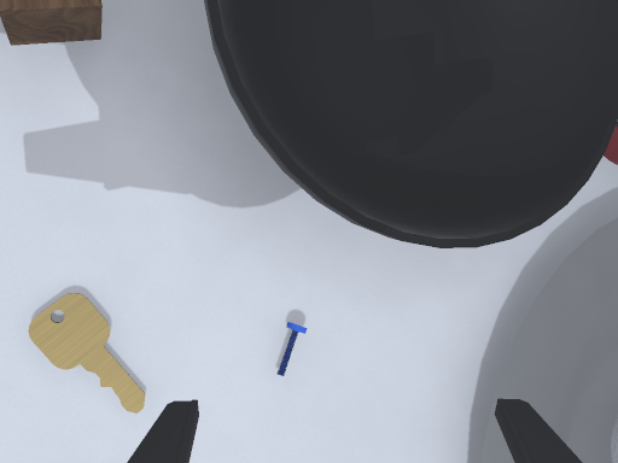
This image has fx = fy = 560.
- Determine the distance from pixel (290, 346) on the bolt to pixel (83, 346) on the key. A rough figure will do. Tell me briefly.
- About 3 inches.
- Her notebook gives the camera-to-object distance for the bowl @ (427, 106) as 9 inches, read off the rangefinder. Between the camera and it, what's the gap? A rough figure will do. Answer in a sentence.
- That's 9 inches.
